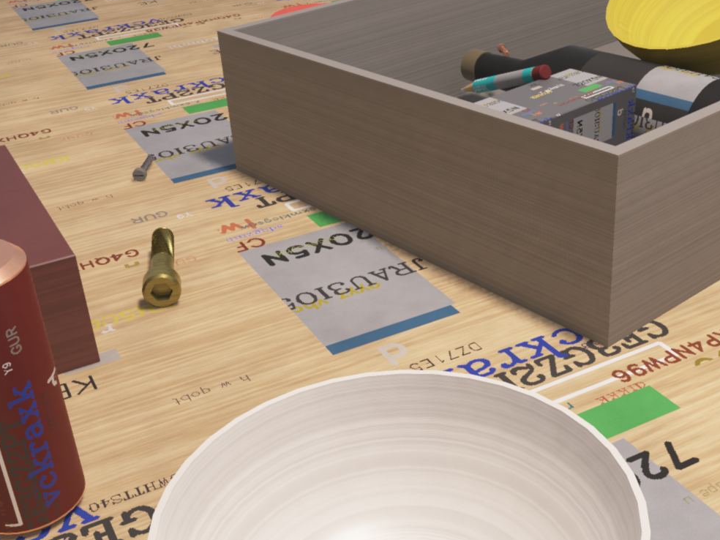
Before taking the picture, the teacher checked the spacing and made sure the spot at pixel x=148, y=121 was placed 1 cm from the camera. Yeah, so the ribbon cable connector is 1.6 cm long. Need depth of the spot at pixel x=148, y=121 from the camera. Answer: About 98.8 cm, going by the photo. Is 1 cm a typo?
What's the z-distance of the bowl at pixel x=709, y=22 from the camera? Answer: 87.5 cm
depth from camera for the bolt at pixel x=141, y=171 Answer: 84.7 cm
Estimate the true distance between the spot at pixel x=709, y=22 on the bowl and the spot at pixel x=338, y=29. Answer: 32.8 cm
